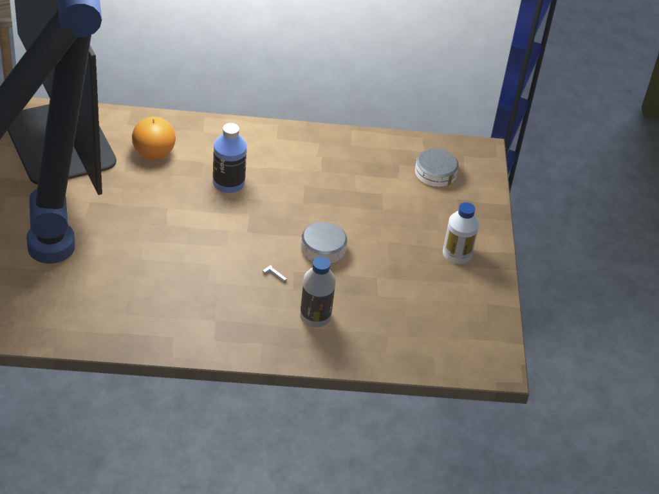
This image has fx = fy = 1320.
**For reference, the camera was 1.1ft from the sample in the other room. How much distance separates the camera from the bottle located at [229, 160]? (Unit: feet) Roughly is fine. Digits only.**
8

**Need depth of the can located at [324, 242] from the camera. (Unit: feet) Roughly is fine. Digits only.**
8

